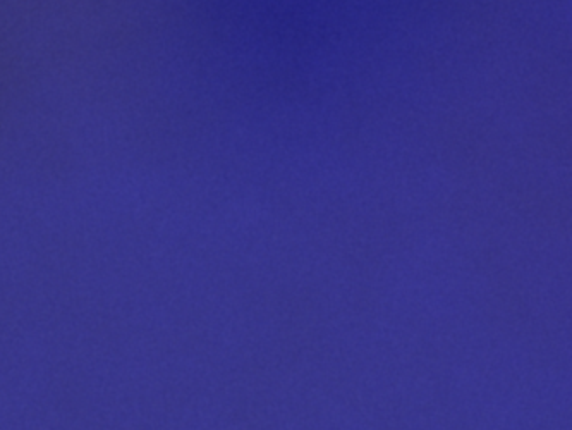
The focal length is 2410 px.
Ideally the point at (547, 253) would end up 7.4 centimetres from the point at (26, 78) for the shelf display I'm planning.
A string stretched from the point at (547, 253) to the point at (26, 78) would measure 8.4 centimetres.
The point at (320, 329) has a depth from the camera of 34.2 centimetres.
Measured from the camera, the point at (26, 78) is 37 centimetres away.
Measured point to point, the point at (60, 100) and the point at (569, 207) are 7.8 centimetres apart.
